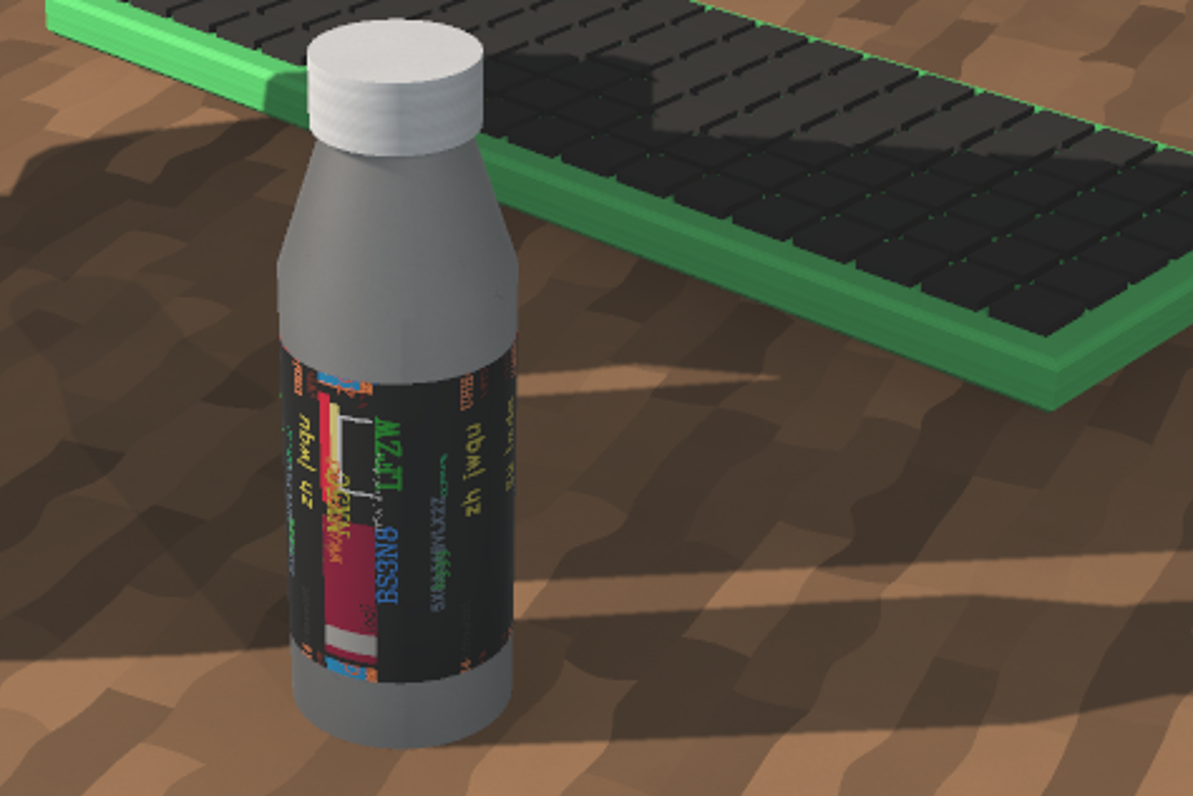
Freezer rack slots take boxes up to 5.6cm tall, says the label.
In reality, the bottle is 4.1cm wide.
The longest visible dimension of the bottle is 13.4cm.
